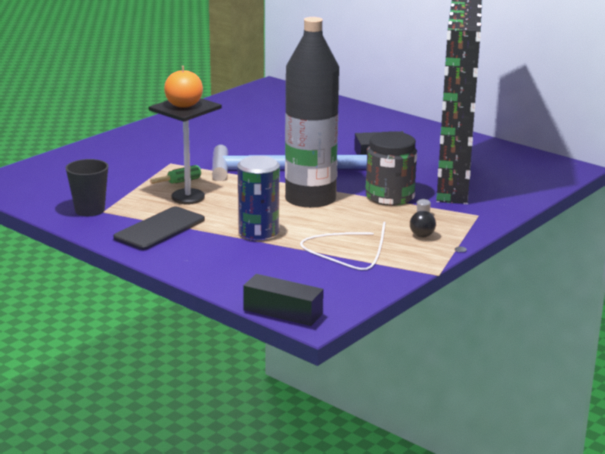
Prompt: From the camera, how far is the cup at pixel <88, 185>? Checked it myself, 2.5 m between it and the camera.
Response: 2.5 m

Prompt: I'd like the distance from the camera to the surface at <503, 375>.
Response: about 3.25 m

